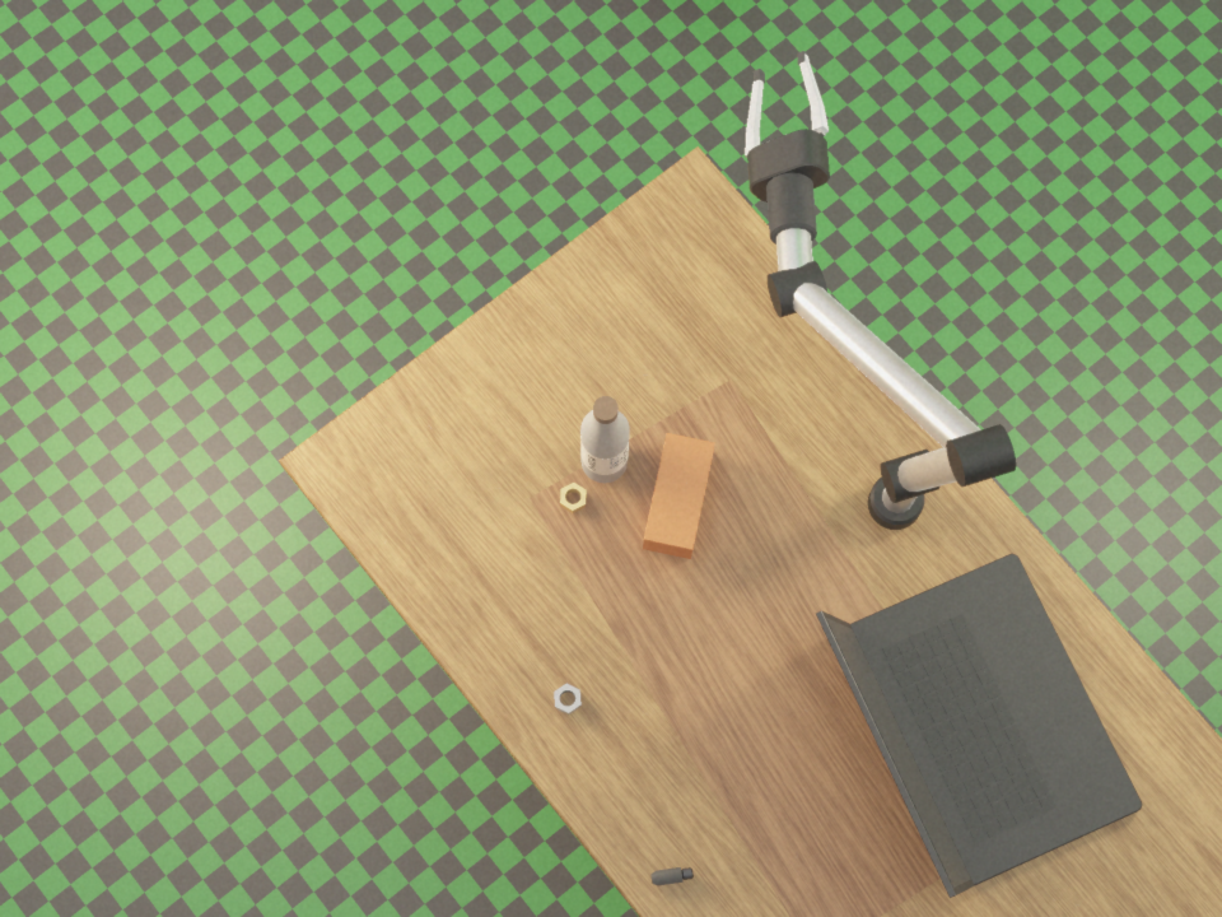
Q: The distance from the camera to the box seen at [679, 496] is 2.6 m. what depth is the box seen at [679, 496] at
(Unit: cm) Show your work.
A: Distance from the camera ~ 260.0 cm (your figure)
Answer: 260.0 cm
